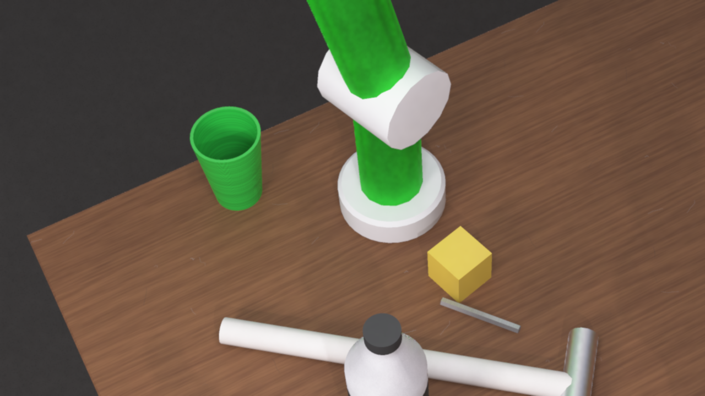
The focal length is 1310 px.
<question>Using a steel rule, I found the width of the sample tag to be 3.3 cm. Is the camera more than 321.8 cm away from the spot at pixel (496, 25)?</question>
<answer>no</answer>
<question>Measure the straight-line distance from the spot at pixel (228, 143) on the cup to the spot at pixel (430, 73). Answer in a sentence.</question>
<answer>My estimate is 27.2 cm.</answer>
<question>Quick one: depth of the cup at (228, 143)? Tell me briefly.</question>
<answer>Close to 131.8 cm.</answer>
